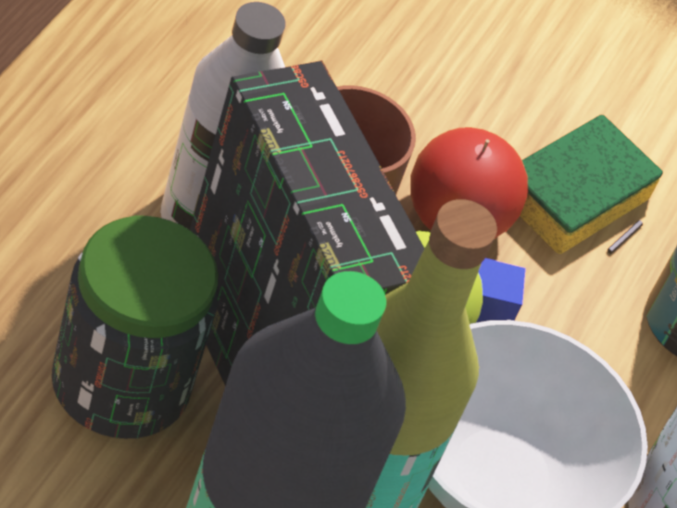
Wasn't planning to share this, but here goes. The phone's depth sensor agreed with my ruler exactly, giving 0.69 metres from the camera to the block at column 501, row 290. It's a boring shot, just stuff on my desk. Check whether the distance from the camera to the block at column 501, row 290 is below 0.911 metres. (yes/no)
Yes.
